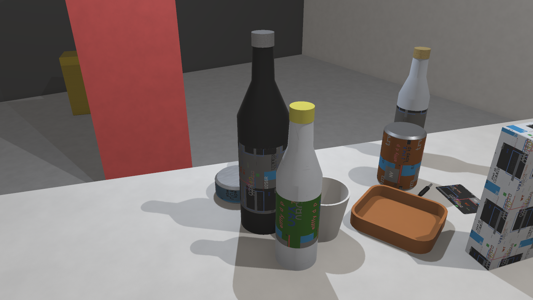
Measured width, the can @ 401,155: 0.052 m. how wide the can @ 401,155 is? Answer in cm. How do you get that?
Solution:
Real size ≈ 5.2 cm (given)
No estimate is needed, so the answer is 5.2 cm.
